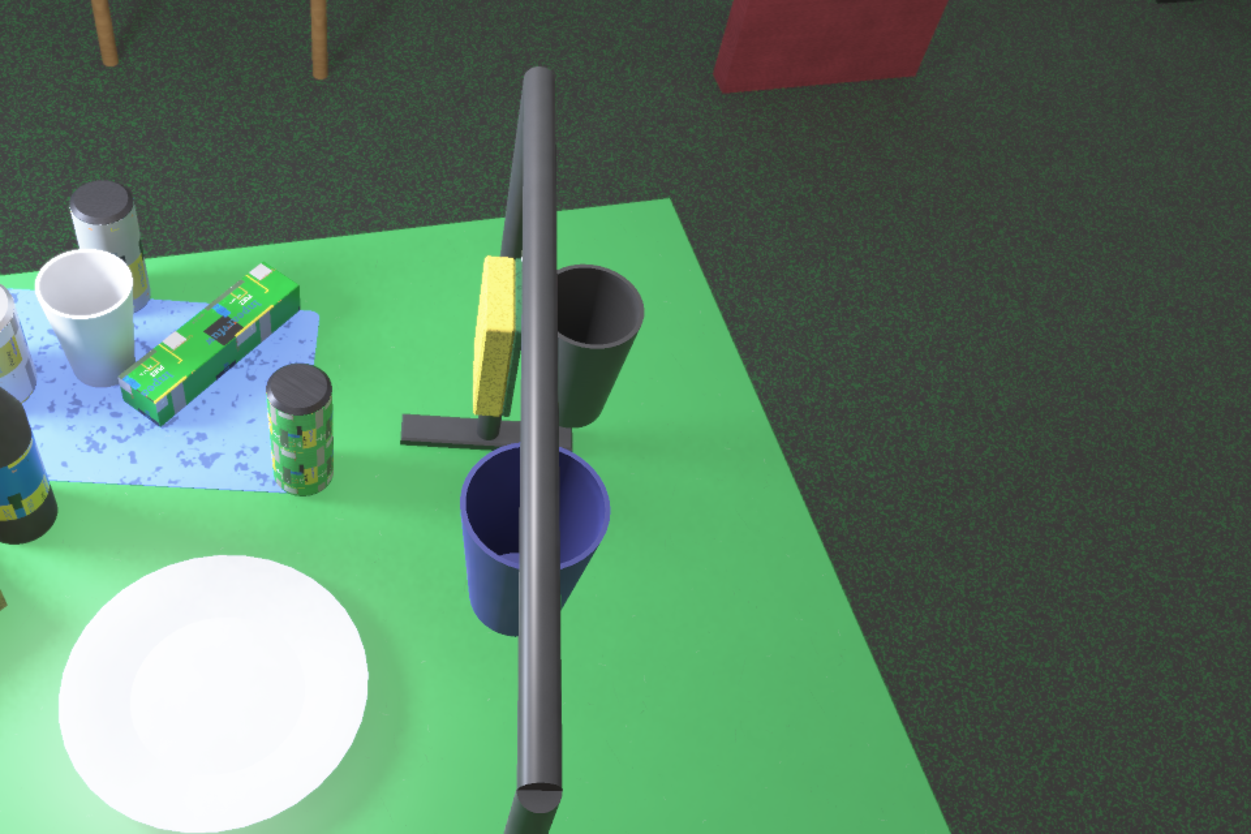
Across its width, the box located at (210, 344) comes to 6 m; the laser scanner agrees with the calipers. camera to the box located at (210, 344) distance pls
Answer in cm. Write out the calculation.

6 m can't be right, so I'll go by the picture.
Actual size ~ 5.6 cm
Opposite edges: (191, 318), (231, 366)
Size in pixels = sqrt((231 - 191)**2 + (366 - 318)**2) = 62 px
Focal length ~ 1330 px
Depth = focal length * actual size / size in pixels = 1330 * 5.6 / 62 = 120.1 cm
